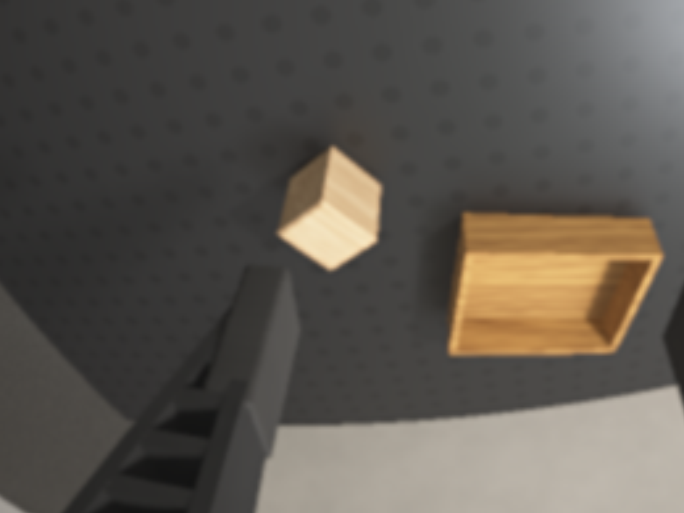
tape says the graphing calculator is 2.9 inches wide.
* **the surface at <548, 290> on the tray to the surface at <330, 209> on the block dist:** 5.7 inches.
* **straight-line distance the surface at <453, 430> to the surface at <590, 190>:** 20.2 inches.
